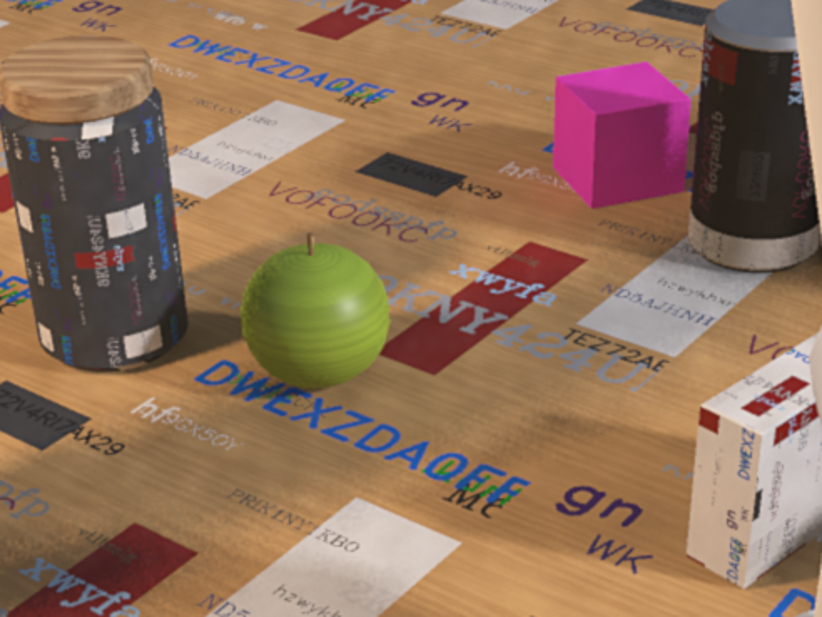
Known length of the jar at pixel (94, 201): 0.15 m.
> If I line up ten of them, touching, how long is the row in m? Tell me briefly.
It works out to 1.5 m.
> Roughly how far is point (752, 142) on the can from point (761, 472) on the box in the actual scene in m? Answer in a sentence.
The 3D distance between point (752, 142) on the can and point (761, 472) on the box comes to 0.248 m.
